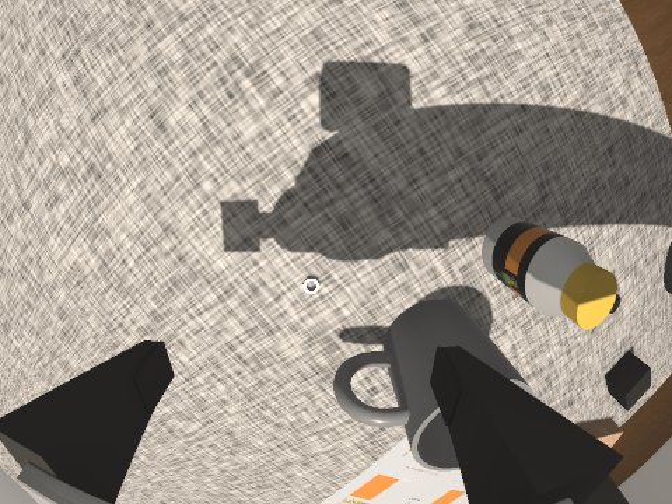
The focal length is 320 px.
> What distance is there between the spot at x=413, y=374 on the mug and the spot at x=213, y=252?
about 139 millimeters
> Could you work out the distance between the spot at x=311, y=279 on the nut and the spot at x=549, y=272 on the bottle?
about 135 millimeters
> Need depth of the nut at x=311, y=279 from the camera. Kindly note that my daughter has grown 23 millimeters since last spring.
about 192 millimeters
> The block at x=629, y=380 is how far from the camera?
about 217 millimeters
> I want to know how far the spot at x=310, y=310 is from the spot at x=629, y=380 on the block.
about 348 millimeters
